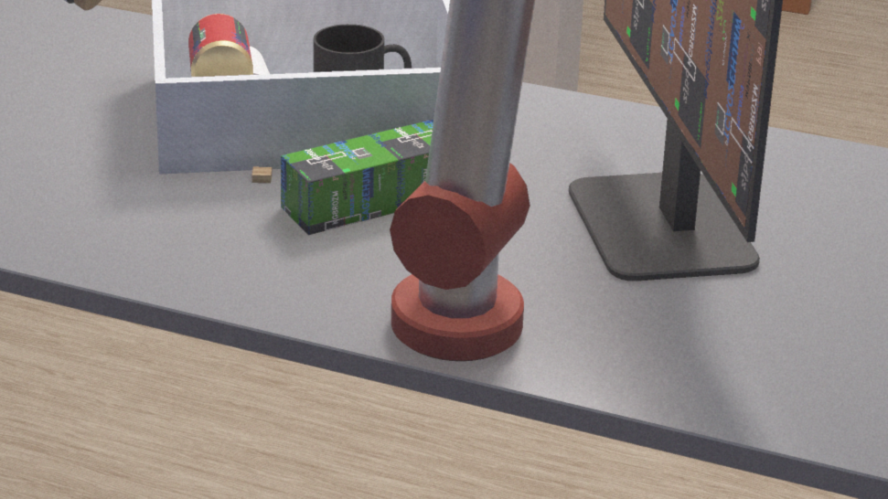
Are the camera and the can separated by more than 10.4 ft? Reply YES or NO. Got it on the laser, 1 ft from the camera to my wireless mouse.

NO

